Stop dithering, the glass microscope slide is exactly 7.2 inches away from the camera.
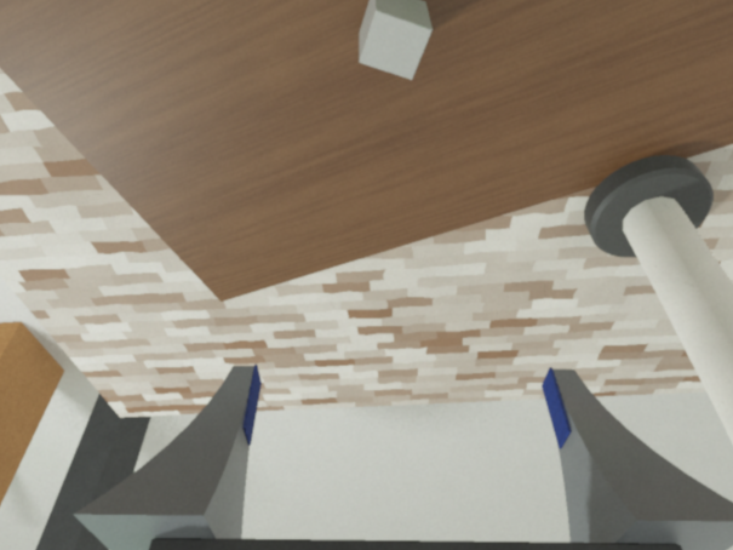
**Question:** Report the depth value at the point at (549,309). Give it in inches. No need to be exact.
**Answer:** 20 inches

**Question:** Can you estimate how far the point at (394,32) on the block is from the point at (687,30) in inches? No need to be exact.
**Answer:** 8 inches

